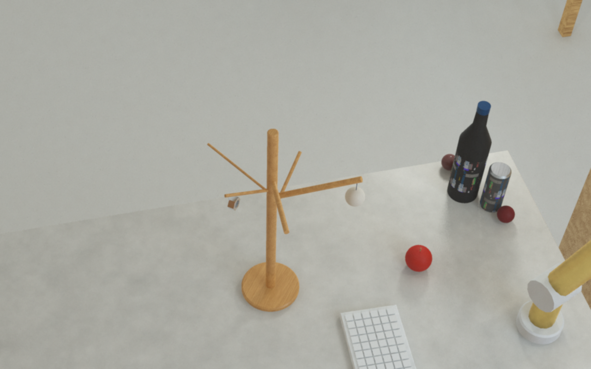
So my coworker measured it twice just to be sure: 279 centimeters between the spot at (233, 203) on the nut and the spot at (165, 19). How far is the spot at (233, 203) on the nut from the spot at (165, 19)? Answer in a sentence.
The vector from the spot at (233, 203) on the nut to the spot at (165, 19) has a length of 279 centimeters.
